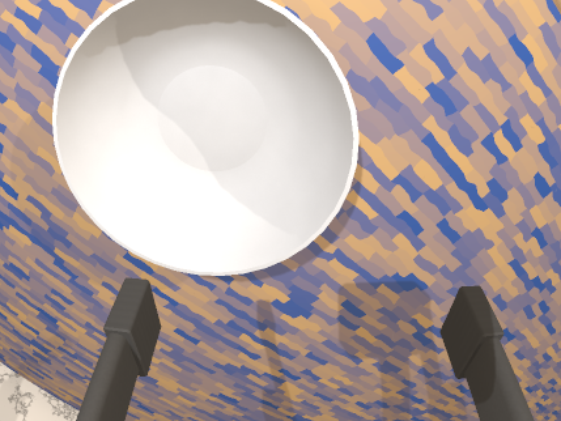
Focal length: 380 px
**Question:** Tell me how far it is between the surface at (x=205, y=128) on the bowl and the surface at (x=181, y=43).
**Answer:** 6 centimeters

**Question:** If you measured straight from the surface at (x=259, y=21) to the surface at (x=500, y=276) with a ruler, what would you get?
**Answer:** 30.1 centimeters

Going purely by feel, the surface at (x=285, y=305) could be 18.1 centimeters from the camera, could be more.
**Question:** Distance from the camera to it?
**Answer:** 33.8 centimeters

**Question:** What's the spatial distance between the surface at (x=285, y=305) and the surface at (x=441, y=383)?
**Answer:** 24.3 centimeters

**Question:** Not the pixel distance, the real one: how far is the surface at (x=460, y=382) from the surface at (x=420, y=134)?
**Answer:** 34.1 centimeters

